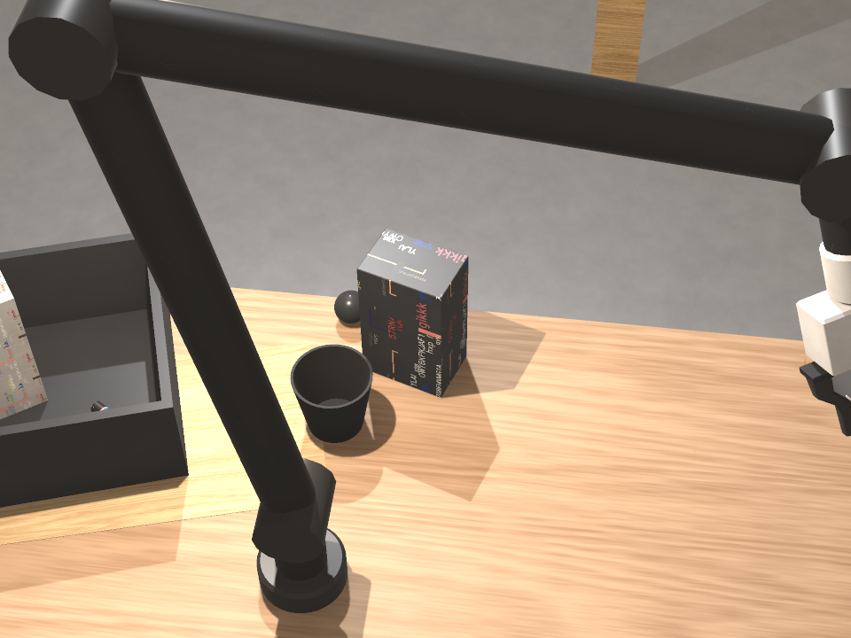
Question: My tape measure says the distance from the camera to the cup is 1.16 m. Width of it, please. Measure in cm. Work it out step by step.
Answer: Distance from the camera = 116.0 cm (from the question)
Edge pixels: (301, 406), (373, 376)
Size in pixels = sqrt((373 - 301)^2 + (406 - 376)^2) = 78 px
Focal length: about 1420 px
Real size = distance from the camera * size in pixels / focal length = 116.0 * 78 / 1420 = 6.4 cm
